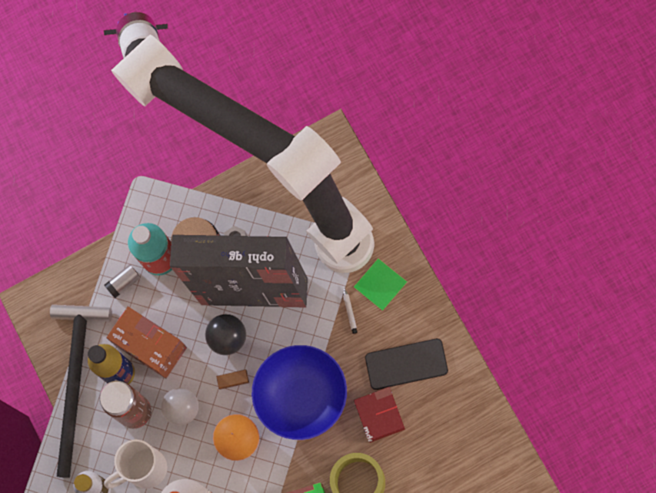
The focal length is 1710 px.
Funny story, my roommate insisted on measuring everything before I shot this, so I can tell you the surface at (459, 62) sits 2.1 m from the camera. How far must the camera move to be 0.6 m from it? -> 1.5 m
